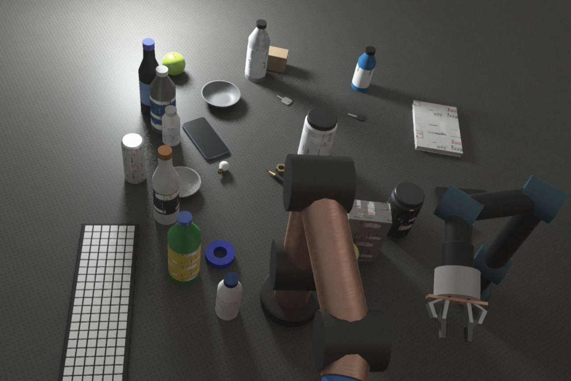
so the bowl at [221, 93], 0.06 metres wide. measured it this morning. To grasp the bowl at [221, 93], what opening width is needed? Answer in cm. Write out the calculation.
Actual size ≈ 6.0 cm (your figure)
There's nothing to calculate: the width is 6.0 cm.
